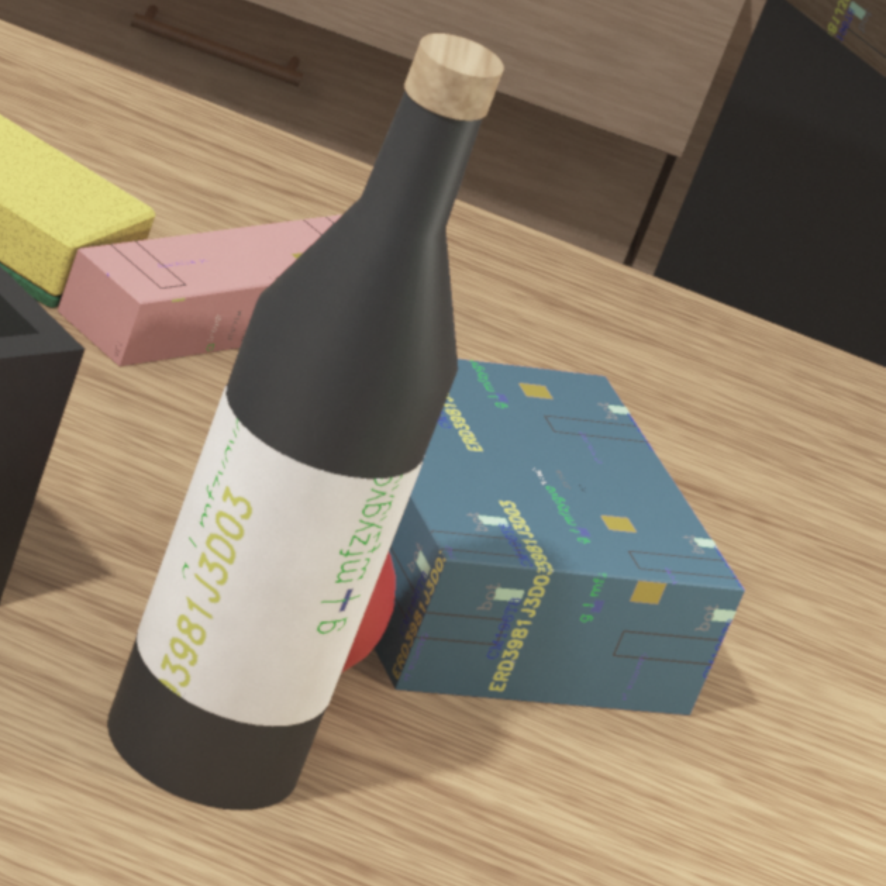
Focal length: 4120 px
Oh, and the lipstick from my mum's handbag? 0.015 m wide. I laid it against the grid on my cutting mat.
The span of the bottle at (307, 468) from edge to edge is 0.07 m.
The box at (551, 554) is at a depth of 1.63 m.
